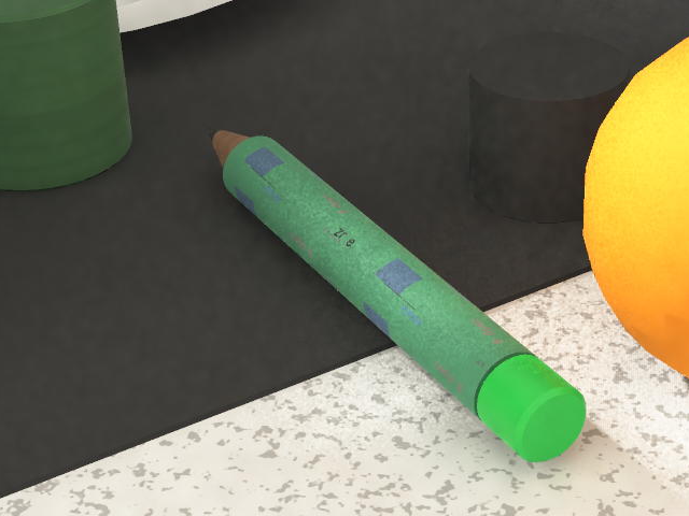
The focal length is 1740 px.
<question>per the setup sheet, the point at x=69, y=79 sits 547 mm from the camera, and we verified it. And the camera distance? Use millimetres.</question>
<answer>547 mm</answer>
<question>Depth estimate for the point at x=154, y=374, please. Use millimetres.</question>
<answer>474 mm</answer>
